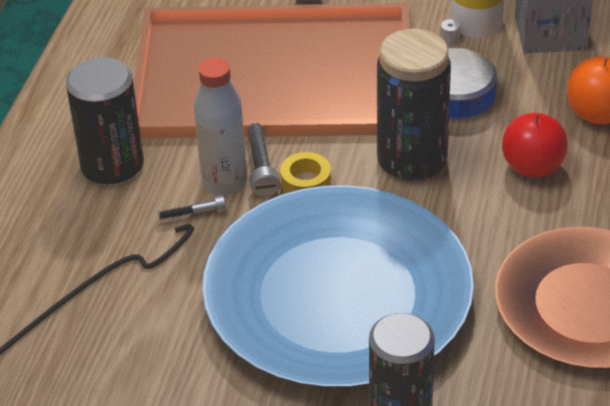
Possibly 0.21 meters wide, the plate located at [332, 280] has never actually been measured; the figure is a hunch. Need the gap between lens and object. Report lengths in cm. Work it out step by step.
Physical span ≈ 25.2 cm
Edge pixels: (202, 285), (473, 285)
Span in the image = 473 - 202 = 271 px
Focal length ≈ 1560 px
Depth = focal length × physical span / span in the image = 1560 × 25.2 / 271 = 145.1 cm
